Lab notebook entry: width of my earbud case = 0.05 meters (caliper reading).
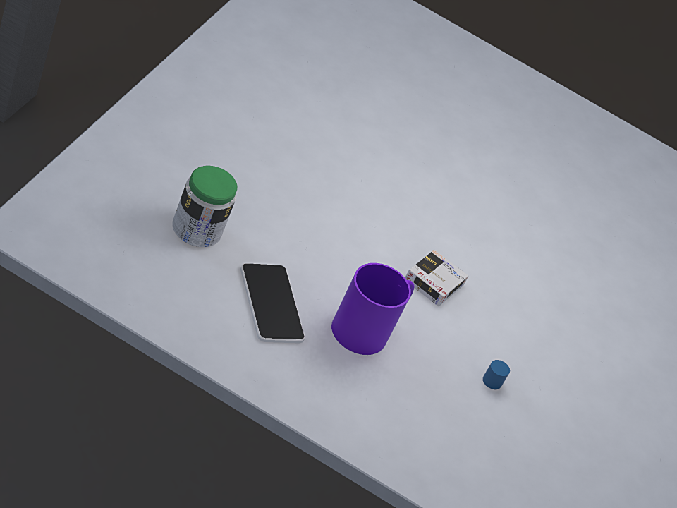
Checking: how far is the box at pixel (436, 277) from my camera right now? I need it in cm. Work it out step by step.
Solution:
Real size ≈ 7.7 cm
Endpoints: (417, 263), (455, 292)
Apparent size = √((455 − 417)² + (292 − 263)²) = 48 px
Focal length ≈ 1680 px
Depth = focal length × real size / apparent size = 1680 × 7.7 / 48 = 269.5 cm
